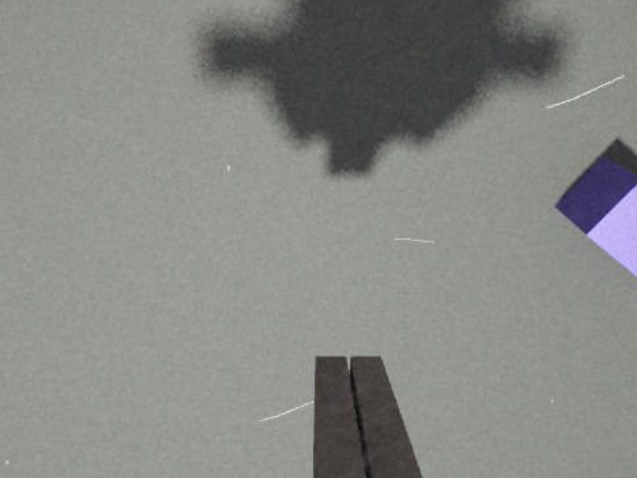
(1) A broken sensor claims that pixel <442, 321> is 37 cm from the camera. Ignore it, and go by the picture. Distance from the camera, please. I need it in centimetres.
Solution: Pixel <442, 321> sits 27.4 cm from the camera.
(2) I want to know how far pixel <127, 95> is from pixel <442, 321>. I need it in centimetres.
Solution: Pixel <127, 95> and pixel <442, 321> are 15.6 cm apart.
